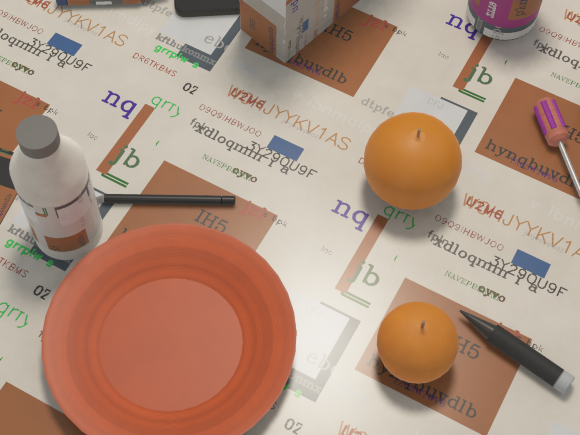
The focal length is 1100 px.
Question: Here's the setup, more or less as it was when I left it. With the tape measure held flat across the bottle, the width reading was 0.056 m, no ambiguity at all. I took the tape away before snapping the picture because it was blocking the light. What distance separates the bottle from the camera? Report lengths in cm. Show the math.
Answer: Physical size ~ 5.6 cm (from the question)
Edges: (19, 198), (89, 175)
Size in the image = sqrt((89 - 19)**2 + (198 - 175)**2) = 74 px
Depth = focal length * physical size / size in the image = 1100 * 5.6 / 74 = 83.2 cm
